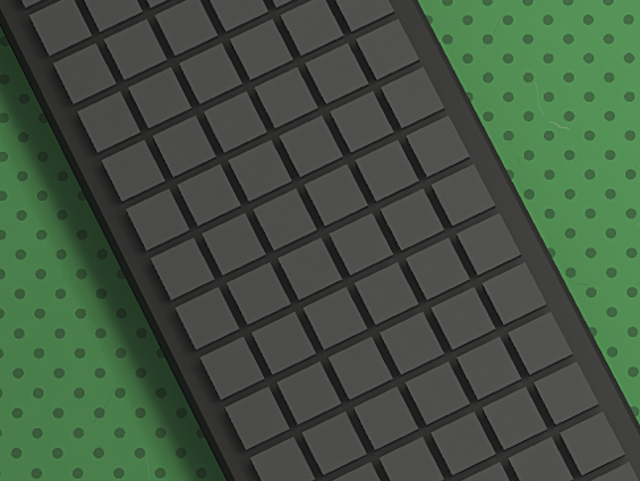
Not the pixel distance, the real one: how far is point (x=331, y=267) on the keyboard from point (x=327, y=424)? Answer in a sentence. It comes to 5 centimeters.
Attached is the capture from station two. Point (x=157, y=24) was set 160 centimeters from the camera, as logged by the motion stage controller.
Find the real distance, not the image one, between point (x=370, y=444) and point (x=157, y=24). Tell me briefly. Straight line: 16 centimeters.
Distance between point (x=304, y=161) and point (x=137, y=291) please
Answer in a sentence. I get 7 centimeters.
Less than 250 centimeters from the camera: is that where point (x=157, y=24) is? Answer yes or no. Yes.
